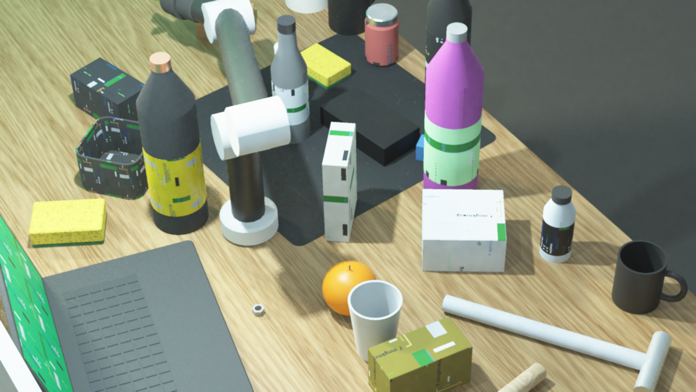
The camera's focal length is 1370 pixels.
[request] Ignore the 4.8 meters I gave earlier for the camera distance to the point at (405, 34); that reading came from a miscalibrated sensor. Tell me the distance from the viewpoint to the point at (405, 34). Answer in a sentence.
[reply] It's about 3.72 meters away.
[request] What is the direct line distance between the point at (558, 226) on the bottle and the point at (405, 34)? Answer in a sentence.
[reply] It comes to 1.76 meters.
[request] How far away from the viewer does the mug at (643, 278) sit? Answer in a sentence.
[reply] The depth is 1.96 meters.
